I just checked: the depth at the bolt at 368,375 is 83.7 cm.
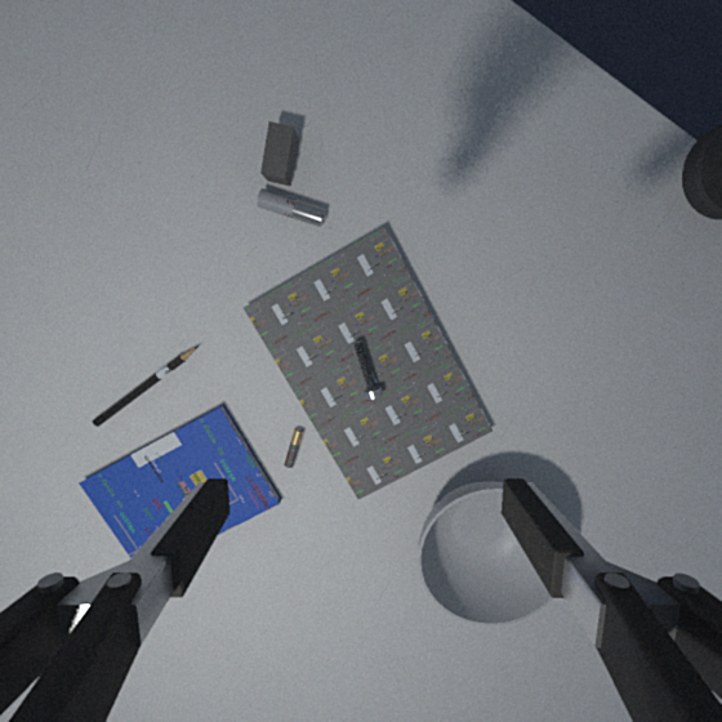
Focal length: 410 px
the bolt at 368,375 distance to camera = 83.7 cm
